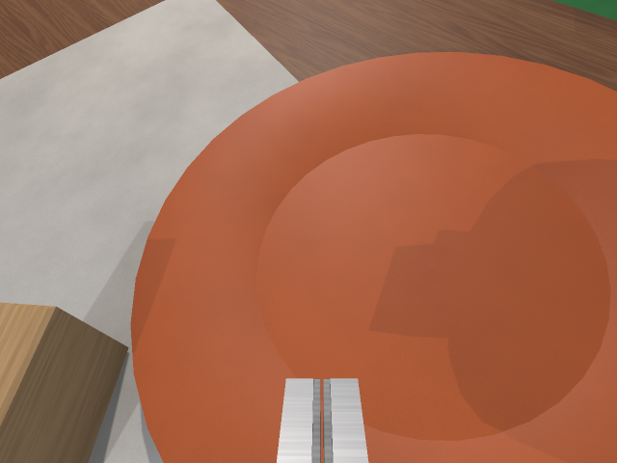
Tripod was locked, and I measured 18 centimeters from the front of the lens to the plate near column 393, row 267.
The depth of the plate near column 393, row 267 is 18 centimeters.
